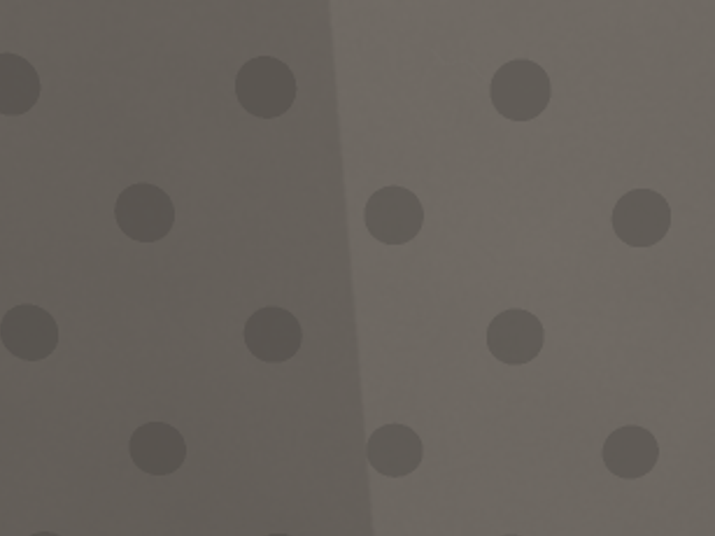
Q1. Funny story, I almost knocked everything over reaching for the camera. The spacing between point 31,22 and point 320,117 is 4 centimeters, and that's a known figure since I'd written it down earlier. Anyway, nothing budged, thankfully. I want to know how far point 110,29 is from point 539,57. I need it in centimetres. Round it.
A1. It comes to 6 centimeters.

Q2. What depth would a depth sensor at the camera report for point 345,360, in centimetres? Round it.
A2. 18 centimeters from the camera.

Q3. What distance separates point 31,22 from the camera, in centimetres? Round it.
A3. It's 18 centimeters away.

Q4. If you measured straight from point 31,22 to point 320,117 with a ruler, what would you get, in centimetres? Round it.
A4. It's 4 centimeters.

